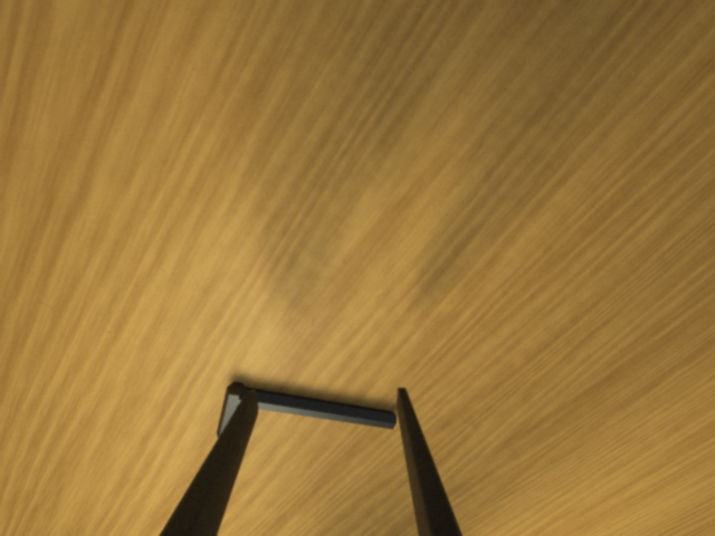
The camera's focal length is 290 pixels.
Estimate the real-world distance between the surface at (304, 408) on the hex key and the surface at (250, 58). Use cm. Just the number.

14.3

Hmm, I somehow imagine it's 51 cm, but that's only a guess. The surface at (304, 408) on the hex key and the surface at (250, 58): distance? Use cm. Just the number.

14.3

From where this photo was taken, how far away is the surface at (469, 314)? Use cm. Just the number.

13.6

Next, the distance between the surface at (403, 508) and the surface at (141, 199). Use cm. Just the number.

24.7

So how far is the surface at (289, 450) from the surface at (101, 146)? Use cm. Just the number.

16.8

